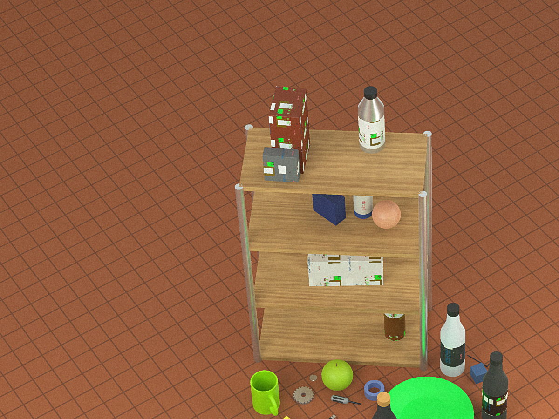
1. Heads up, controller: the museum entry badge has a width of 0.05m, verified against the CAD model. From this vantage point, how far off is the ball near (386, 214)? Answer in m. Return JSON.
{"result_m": 4.45}
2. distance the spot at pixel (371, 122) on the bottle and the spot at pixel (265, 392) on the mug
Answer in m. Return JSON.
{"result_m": 0.75}
